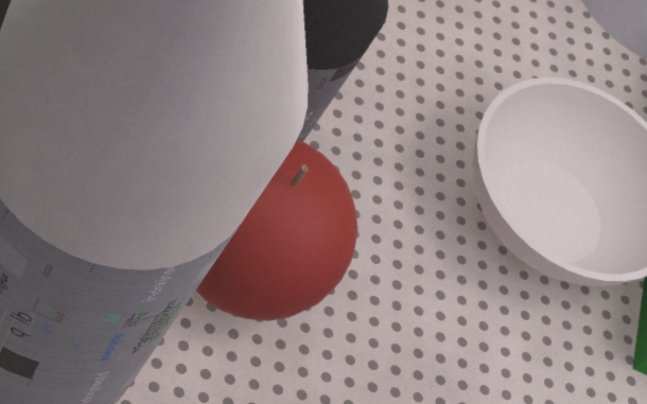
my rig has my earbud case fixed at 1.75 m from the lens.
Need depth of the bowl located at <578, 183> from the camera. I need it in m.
0.65 m.
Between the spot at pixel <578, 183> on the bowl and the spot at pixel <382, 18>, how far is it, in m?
0.15 m.
